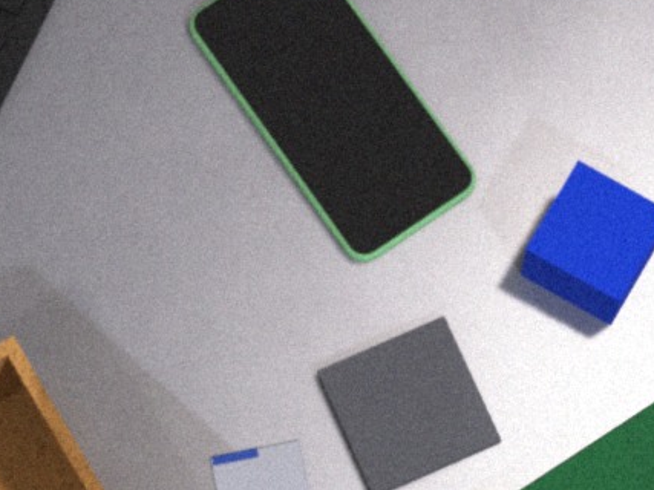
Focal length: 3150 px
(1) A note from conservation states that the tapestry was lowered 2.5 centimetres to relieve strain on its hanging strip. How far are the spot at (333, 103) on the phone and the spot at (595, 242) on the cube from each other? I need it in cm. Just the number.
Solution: 15
